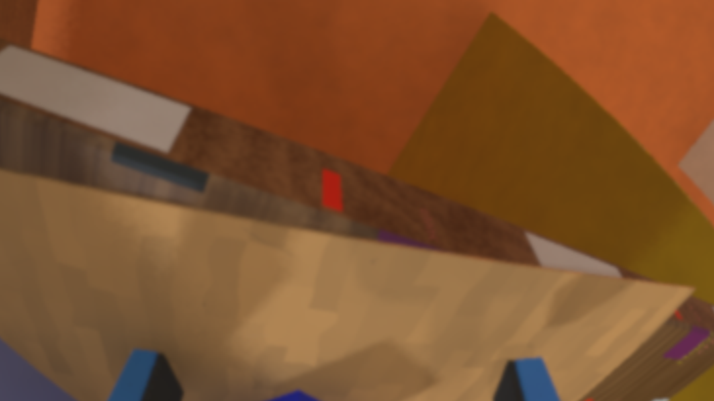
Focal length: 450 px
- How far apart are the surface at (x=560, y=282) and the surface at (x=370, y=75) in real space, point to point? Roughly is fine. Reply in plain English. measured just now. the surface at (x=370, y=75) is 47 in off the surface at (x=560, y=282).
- The straight-line distance between the surface at (x=560, y=282) and the surface at (x=370, y=75) is 47 in.
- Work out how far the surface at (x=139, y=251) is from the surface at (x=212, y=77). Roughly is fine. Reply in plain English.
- Taking depth into account, the surface at (x=139, y=251) and the surface at (x=212, y=77) are 48 in apart.
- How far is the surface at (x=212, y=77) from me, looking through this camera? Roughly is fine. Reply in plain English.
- The surface at (x=212, y=77) is at a depth of 49 in.
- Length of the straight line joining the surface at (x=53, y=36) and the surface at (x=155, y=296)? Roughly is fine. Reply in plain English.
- Taking depth into account, the surface at (x=53, y=36) and the surface at (x=155, y=296) are 54 in apart.
